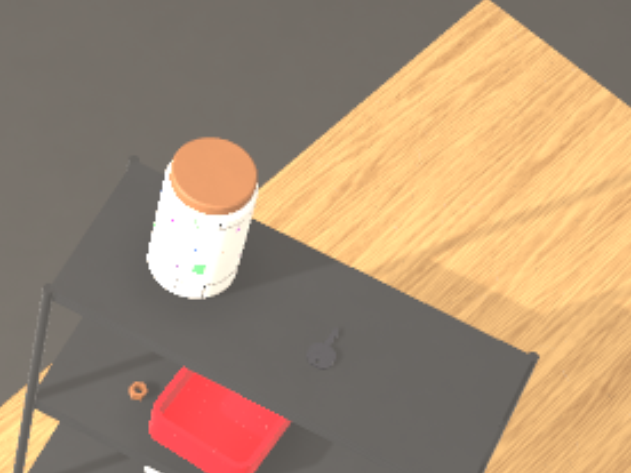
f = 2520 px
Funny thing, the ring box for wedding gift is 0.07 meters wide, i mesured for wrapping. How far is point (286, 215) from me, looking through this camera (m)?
3 meters

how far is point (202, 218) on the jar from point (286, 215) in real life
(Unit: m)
0.72 meters

